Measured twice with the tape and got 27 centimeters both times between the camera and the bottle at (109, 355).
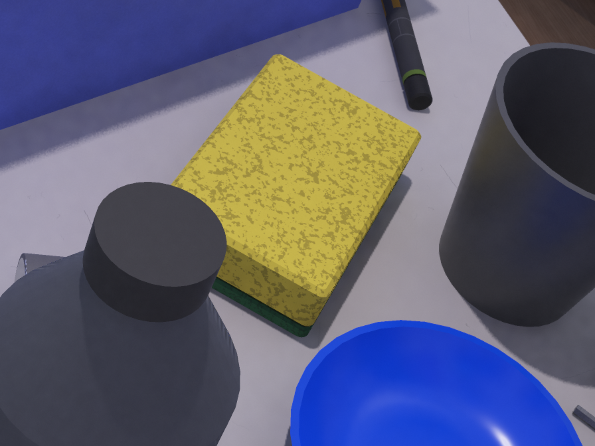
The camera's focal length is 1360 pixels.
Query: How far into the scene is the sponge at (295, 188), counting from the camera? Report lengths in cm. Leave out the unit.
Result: 45.4
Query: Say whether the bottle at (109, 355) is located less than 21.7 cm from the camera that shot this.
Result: No
